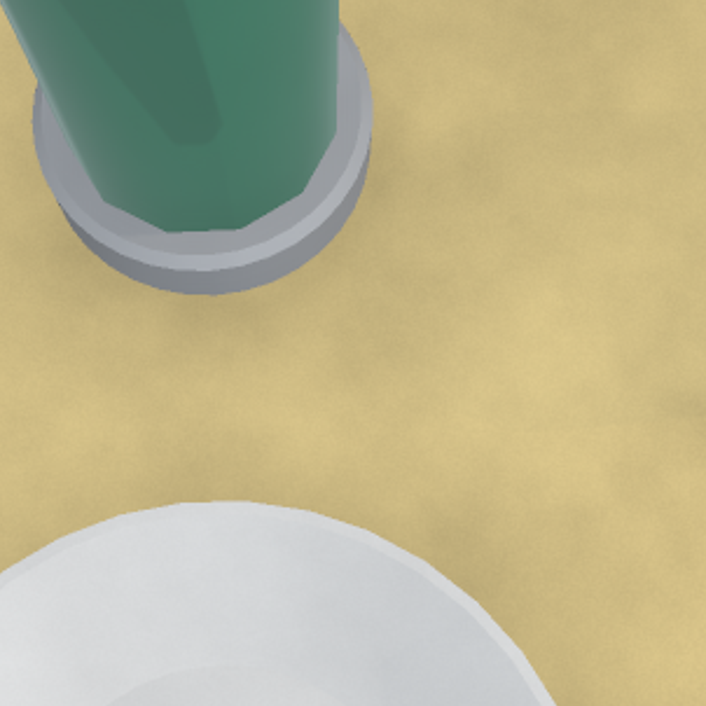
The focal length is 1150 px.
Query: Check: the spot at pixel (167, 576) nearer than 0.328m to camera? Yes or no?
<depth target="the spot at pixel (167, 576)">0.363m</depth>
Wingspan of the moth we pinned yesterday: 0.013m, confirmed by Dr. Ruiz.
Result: no
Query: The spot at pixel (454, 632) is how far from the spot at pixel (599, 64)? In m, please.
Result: about 0.224m
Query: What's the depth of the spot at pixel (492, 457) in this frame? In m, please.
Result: about 0.4m
